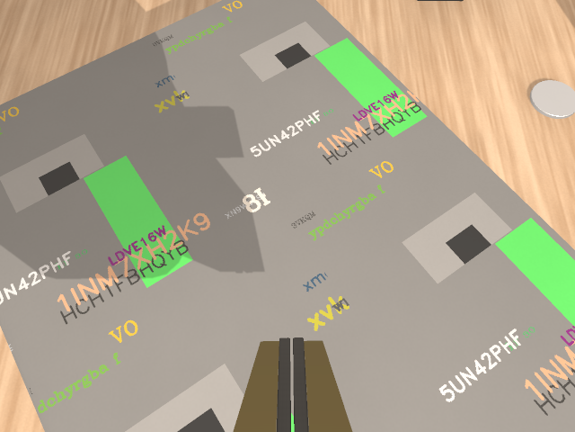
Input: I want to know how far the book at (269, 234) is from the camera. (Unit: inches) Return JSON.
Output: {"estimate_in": 6.3}
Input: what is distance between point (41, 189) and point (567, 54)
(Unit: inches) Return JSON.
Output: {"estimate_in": 9.5}
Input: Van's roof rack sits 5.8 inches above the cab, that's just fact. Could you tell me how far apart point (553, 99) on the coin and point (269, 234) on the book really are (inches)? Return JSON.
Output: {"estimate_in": 6}
